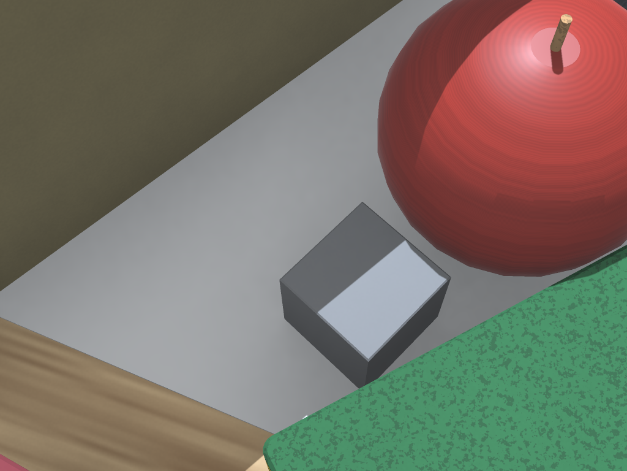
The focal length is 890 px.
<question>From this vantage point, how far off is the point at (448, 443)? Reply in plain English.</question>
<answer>7.8 in.</answer>
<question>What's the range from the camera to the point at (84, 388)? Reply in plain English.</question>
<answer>It's 9.6 in away.</answer>
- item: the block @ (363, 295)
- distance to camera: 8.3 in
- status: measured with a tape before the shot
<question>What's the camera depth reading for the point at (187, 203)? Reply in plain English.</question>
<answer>It's 10 in away.</answer>
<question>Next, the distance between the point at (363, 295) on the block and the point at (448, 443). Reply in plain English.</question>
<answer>1.6 in</answer>
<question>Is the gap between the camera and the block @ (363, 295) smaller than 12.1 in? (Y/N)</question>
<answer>Y</answer>
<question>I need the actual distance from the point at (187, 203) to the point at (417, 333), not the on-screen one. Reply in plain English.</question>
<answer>Straight line: 3 in.</answer>
